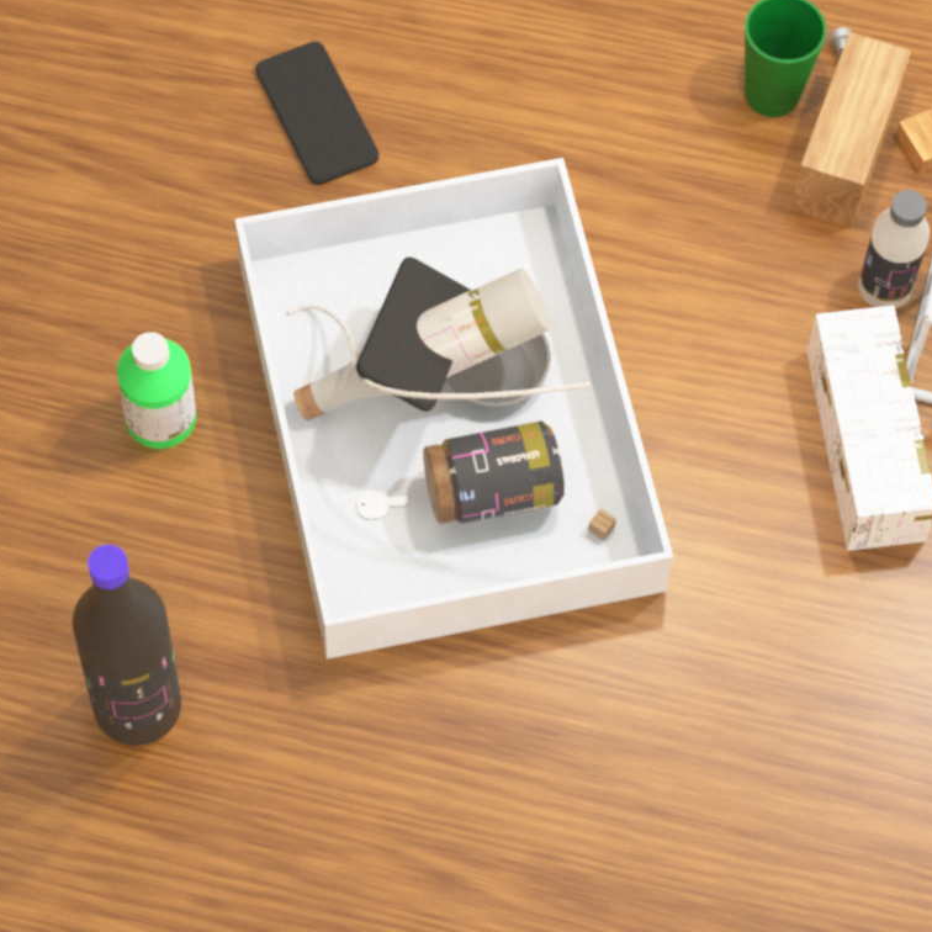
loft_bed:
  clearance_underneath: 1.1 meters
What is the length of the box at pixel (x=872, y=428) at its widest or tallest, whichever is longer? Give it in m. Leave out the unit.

0.21

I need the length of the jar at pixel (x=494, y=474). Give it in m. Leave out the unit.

0.12

